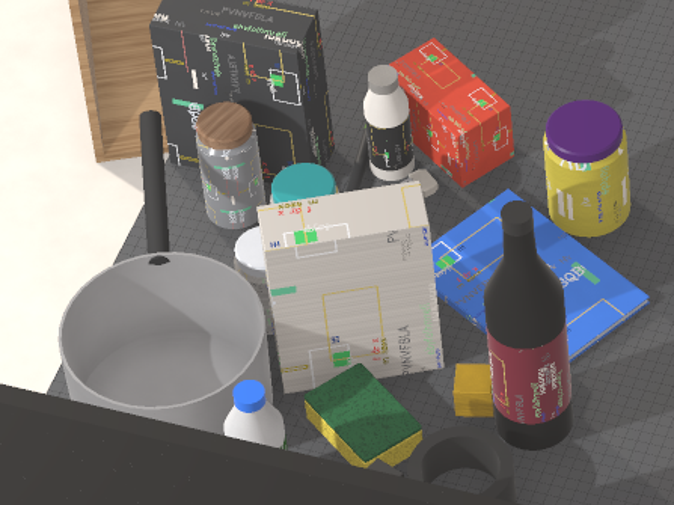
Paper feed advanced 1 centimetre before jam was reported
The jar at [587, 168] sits 512 centimetres from the camera.
